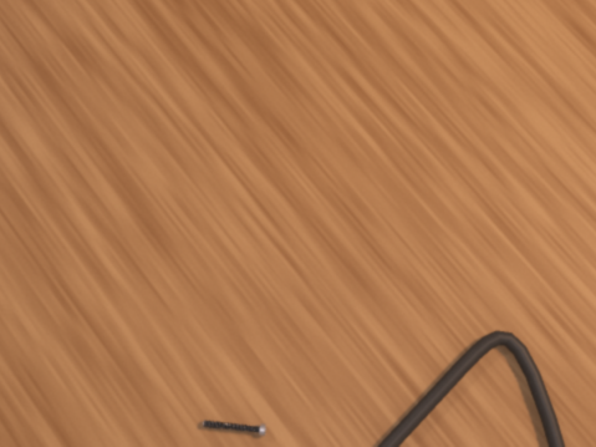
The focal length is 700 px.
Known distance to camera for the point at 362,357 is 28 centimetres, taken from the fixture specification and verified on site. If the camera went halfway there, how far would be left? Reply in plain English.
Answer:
That comes to 14 centimetres.
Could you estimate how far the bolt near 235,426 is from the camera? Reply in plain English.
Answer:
The depth is 27 centimetres.
